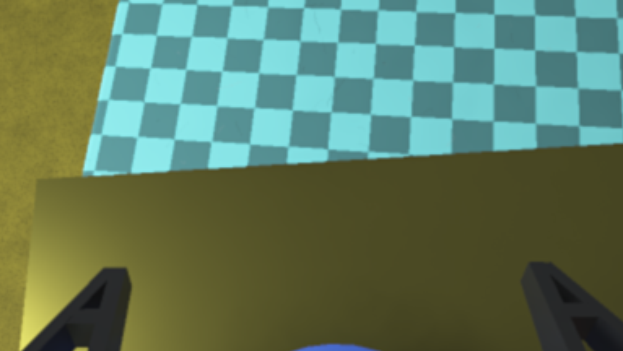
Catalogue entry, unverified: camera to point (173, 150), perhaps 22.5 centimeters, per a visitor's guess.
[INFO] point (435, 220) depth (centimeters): 24.1
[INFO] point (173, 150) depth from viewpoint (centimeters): 25.7
